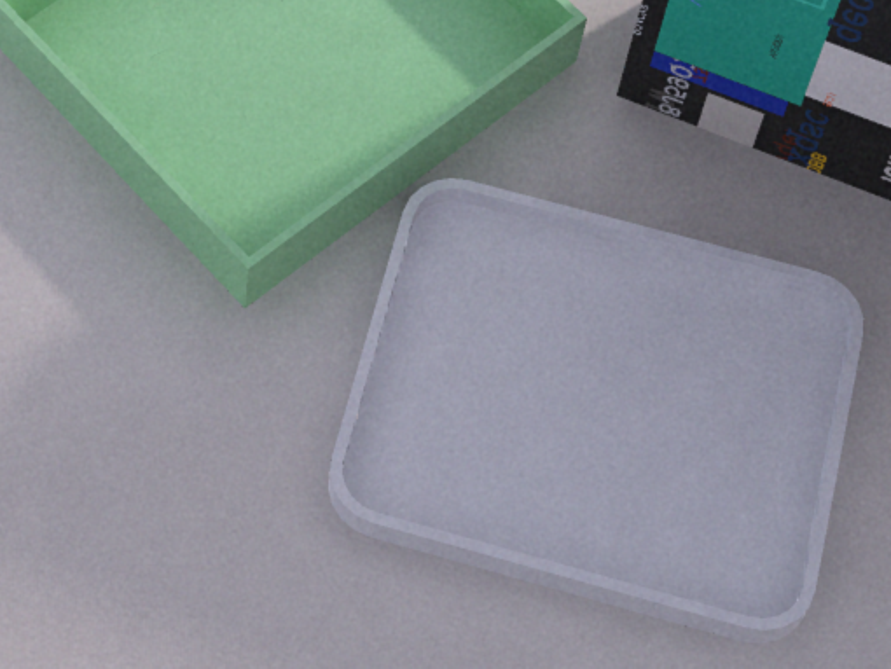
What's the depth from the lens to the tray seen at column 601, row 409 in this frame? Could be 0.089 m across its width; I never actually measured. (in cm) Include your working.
Physical size ~ 18.1 cm
Edge pixels: (366, 340), (835, 472)
Size in pixels = sqrt((835 - 366)**2 + (472 - 340)**2) = 487 px
Focal length ~ 2960 px
Depth = focal length * physical size / size in pixels = 2960 * 18.1 / 487 = 110.0 cm
